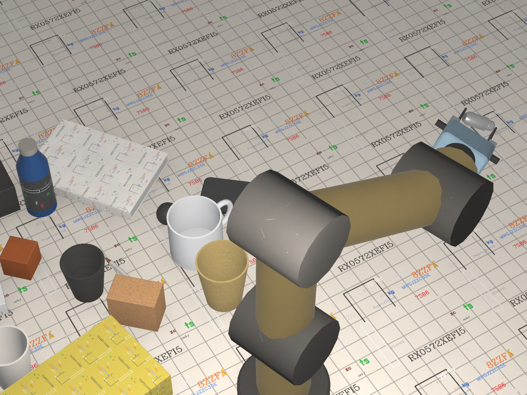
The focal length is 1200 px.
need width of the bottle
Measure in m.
Roughly 0.05 m.
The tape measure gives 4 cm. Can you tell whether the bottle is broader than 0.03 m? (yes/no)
Yes.
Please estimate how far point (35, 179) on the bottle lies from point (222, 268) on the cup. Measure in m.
Roughly 0.27 m.
